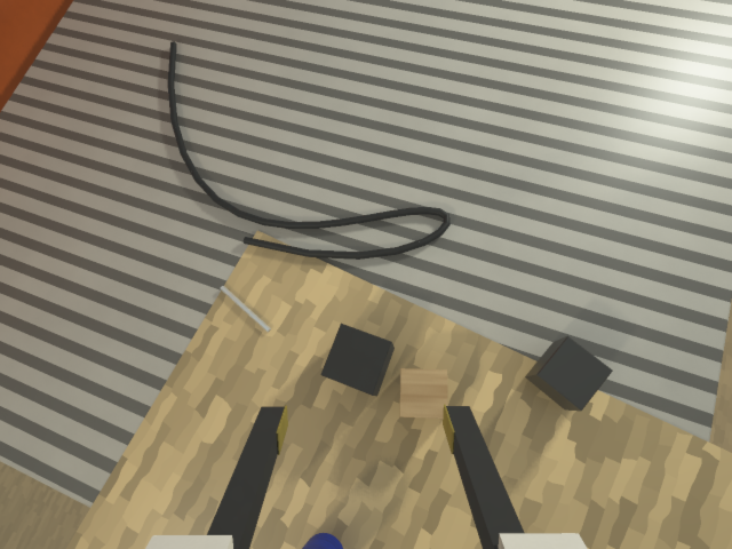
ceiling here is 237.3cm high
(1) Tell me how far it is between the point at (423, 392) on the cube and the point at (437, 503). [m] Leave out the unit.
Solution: 0.074
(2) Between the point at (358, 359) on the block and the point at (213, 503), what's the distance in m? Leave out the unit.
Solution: 0.143
